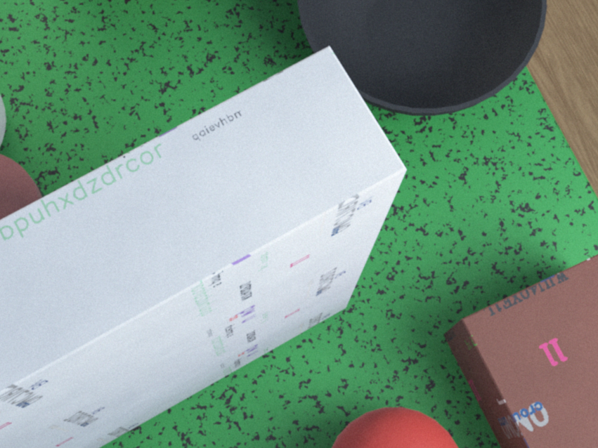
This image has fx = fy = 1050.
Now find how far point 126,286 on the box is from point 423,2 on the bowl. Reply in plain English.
In the real scene, point 423,2 on the bowl and point 126,286 on the box are separated by 16.3 in, point to point.
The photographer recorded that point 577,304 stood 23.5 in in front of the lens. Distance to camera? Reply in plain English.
The camera is separated from point 577,304 by 23.5 in.
